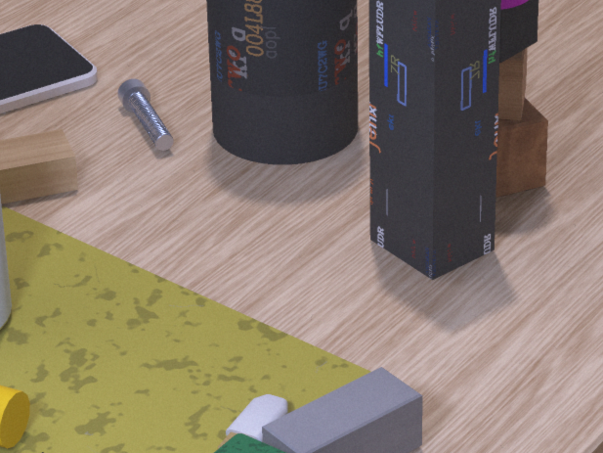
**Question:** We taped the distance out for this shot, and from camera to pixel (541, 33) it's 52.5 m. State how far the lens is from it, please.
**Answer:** That 52.5 m doesn't fit this picture. I'd estimate 52.5 inches.

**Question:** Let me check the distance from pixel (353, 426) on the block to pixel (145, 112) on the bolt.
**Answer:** 12.2 inches

